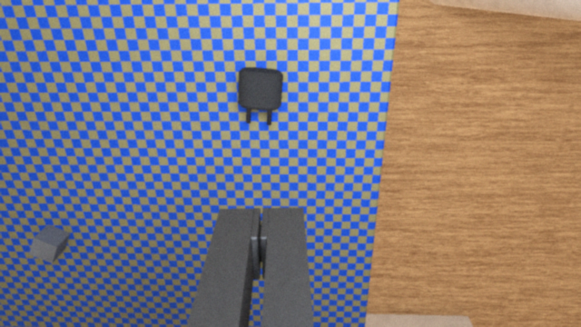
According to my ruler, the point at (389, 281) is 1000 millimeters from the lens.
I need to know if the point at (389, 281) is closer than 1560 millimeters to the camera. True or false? True
